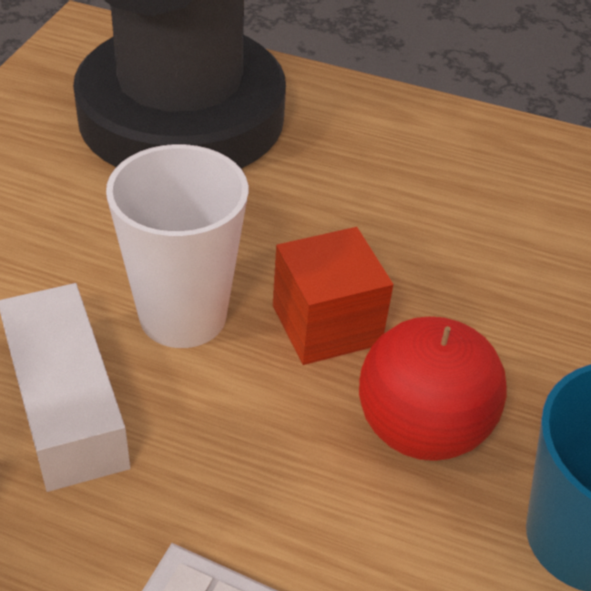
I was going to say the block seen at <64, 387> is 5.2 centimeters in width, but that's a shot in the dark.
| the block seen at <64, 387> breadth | 4.1 centimeters. |
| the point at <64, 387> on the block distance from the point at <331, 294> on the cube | 14 centimeters. |
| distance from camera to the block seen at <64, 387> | 45.8 centimeters. |
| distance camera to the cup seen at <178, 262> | 46.3 centimeters. |
